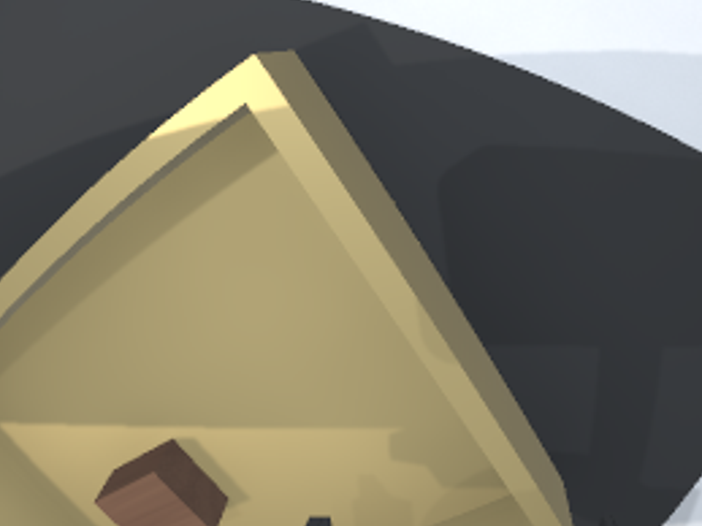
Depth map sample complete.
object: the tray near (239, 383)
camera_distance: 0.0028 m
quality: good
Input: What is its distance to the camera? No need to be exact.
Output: Roughly 0.14 m. The 0.0028 m figure must have the wrong number or unit.
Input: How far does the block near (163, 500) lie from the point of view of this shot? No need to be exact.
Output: 0.15 m
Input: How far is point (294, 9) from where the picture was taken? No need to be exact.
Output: 0.11 m
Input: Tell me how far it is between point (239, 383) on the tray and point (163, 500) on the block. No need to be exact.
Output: 0.04 m
